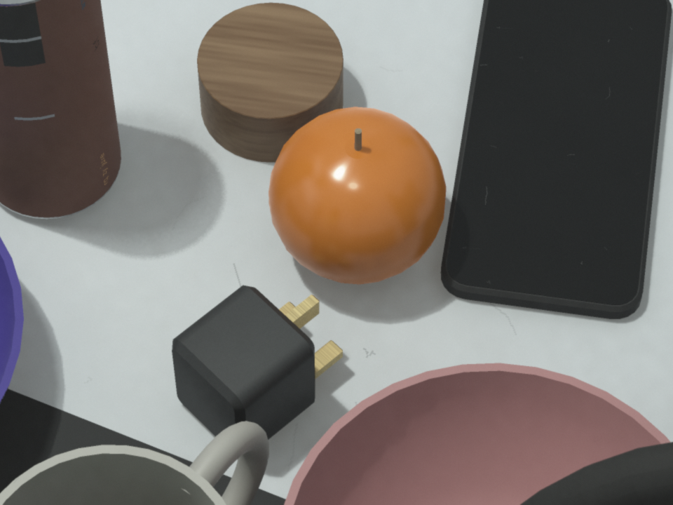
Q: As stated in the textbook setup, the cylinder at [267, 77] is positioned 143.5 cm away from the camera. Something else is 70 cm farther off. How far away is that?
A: 213.5 cm
